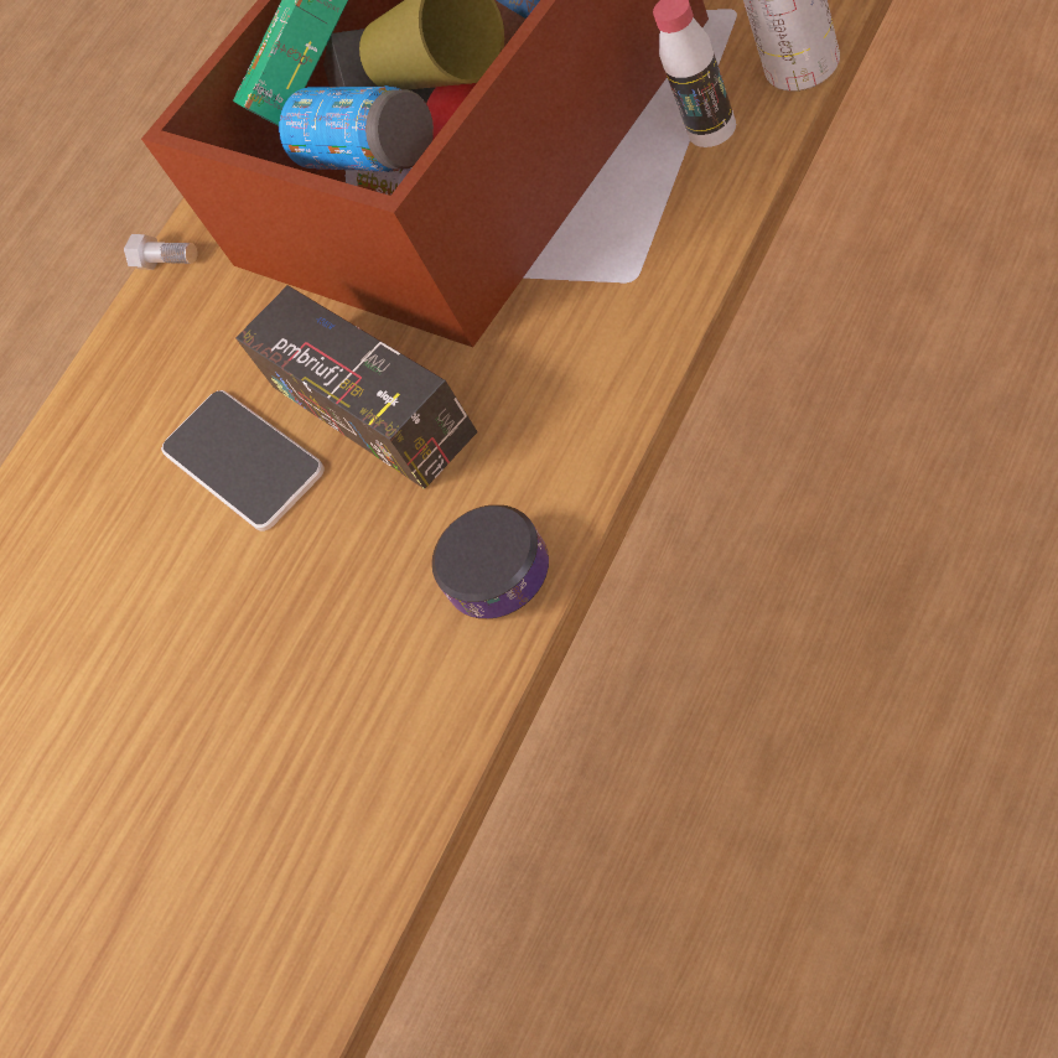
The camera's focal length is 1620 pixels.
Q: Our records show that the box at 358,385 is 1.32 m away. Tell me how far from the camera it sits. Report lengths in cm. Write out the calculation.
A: Depth = 132.0 cm (as stated)
There's nothing to calculate: the depth is 132.0 cm.
